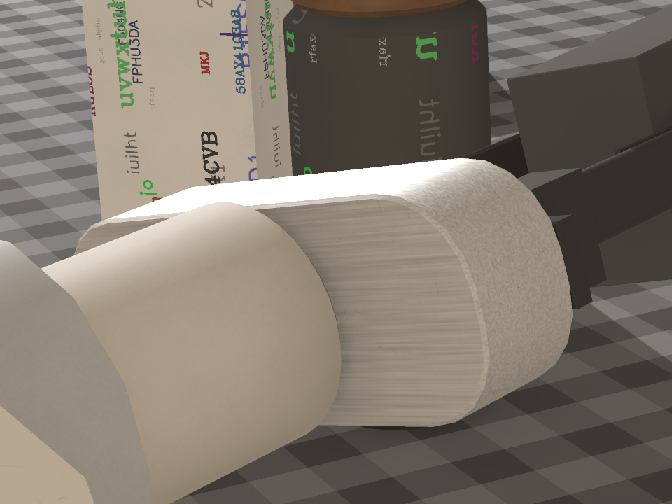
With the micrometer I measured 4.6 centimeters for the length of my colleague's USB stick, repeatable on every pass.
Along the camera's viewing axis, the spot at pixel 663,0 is 120.8 centimeters out.
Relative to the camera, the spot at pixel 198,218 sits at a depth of 46.2 centimeters.
